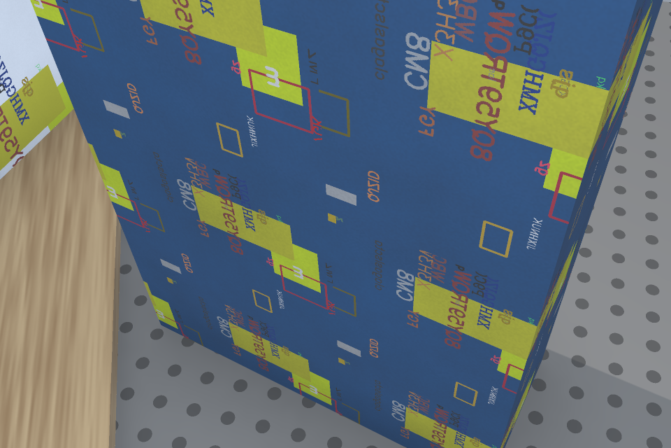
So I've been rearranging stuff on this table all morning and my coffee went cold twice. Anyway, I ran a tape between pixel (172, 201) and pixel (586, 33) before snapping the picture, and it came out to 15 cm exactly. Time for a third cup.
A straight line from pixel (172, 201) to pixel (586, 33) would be 15 cm long.
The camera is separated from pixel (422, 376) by 23 cm.
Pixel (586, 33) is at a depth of 12 cm.
